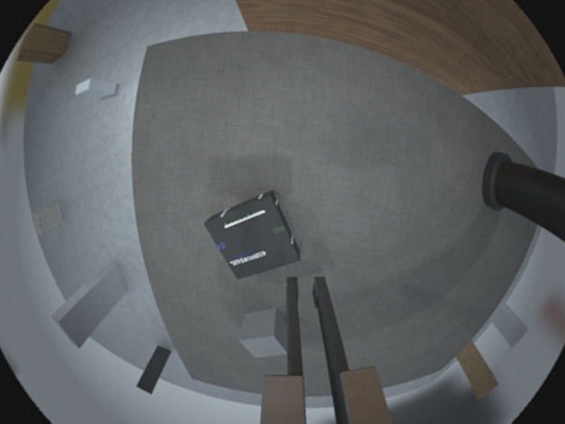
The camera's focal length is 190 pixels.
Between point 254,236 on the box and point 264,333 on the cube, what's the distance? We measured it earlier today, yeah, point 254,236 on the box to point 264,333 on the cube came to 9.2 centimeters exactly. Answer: 9.2 centimeters
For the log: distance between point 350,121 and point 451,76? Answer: 52.8 centimeters
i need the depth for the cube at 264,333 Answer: 14.9 centimeters
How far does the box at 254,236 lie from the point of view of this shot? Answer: 13.3 centimeters
